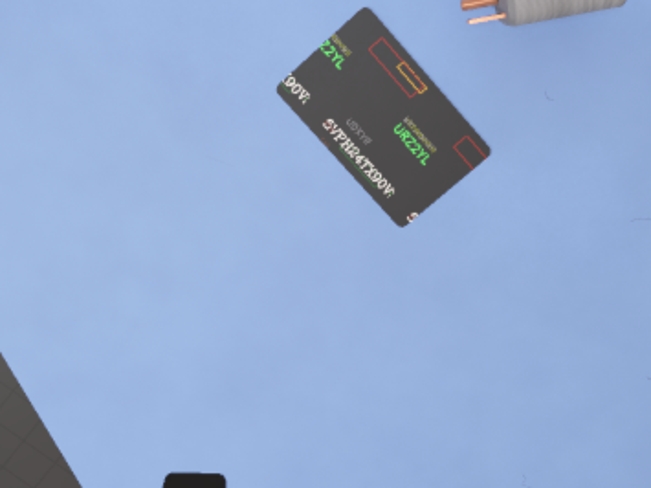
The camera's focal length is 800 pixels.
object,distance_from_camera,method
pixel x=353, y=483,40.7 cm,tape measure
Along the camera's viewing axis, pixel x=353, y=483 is 40.7 cm out.
